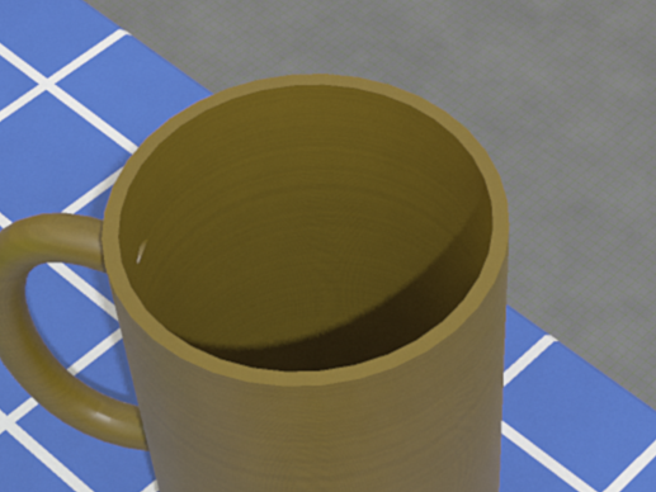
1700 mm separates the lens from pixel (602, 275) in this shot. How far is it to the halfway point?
850 mm.
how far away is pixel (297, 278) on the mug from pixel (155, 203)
~58 mm.
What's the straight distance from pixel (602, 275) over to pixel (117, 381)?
~1261 mm.
